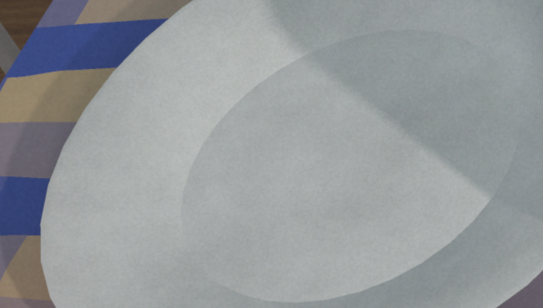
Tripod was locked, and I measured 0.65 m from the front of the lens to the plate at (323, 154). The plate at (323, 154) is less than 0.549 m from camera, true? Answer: nope
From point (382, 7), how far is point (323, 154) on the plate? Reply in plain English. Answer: Straight line: 0.083 m.
